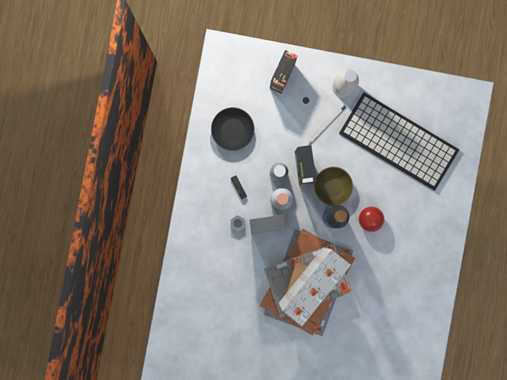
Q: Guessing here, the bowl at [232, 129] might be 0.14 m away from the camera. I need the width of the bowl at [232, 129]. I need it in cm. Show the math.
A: Distance ≈ 311.4 cm
Endpoints: (210, 129), (254, 129)
Span in pixels = 254 − 210 = 44 px
Focal length ≈ 1160 px
Physical span = distance × span in pixels ÷ focal length = 311.4 × 44 ÷ 1160 = 11.8 cm
